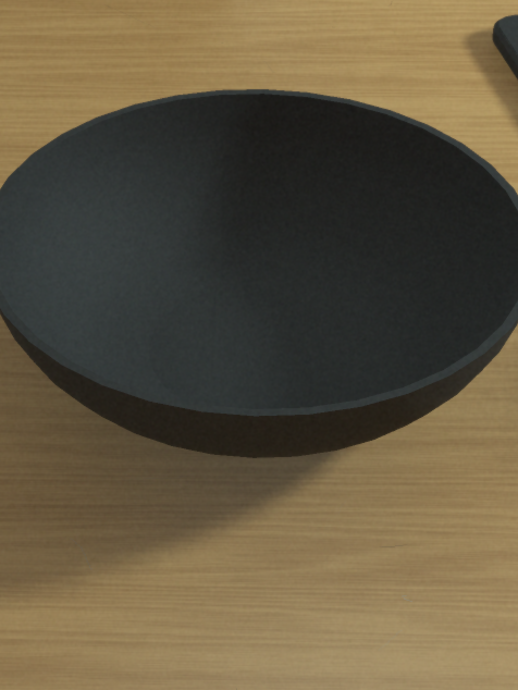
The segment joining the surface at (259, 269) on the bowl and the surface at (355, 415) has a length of 133 mm.
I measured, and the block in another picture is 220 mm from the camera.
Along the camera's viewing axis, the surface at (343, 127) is 735 mm out.
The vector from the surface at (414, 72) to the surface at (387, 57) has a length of 15 mm.
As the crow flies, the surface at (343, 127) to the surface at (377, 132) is 12 mm.
